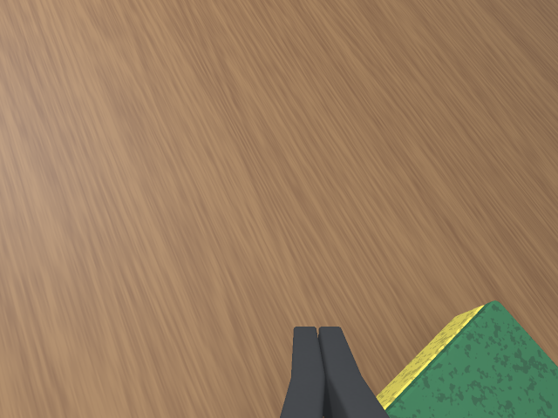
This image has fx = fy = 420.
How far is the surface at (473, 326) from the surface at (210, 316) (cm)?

approximately 10 cm

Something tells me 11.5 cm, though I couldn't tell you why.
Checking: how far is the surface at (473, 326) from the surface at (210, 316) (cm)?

approximately 10 cm

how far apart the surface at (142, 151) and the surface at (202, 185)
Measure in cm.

approximately 3.1 cm

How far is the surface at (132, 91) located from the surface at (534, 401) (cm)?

approximately 21.3 cm

